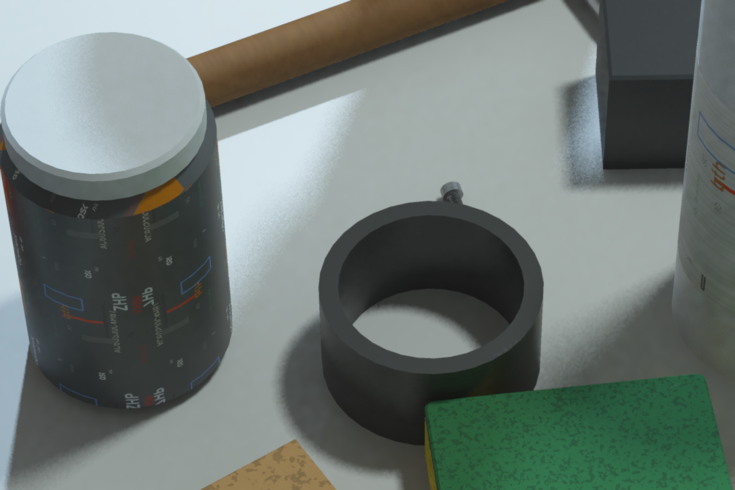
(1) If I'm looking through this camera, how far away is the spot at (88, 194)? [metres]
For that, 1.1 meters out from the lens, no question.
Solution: 1.1 meters, as you mentioned.
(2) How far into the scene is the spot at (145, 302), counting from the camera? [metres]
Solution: It's 1.15 meters away.
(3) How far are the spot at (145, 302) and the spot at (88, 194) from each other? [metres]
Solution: I get 0.06 meters.
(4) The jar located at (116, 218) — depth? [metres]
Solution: That's 1.11 meters.
